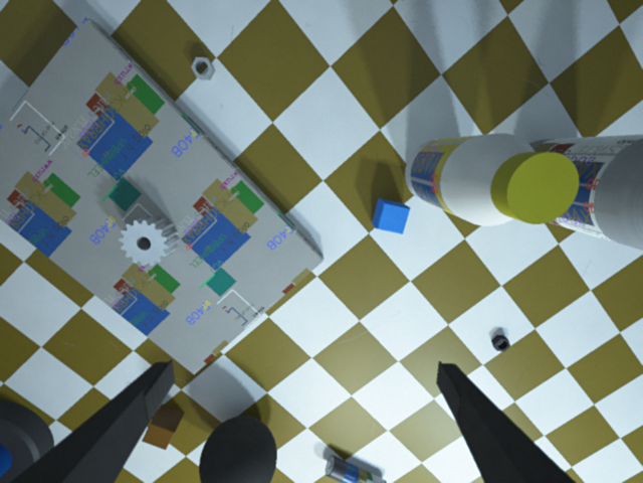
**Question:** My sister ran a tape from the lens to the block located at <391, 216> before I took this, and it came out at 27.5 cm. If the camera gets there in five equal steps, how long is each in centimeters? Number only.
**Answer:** 5.5

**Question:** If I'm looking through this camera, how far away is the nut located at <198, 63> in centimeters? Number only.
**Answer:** 25.7

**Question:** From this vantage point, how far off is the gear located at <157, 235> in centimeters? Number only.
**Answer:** 25.9

